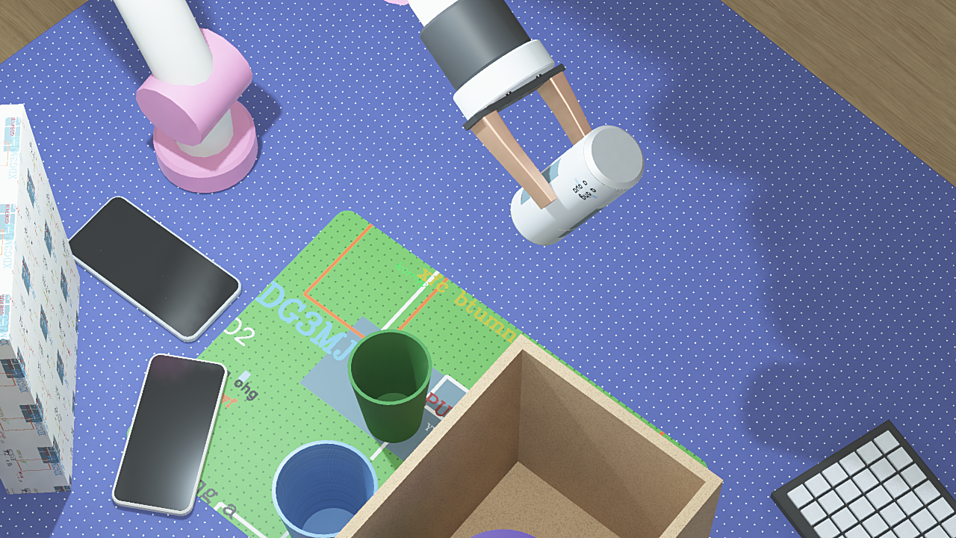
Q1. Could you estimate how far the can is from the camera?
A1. 166 centimetres

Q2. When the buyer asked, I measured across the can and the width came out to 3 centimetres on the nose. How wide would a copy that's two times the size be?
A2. 6 centimetres

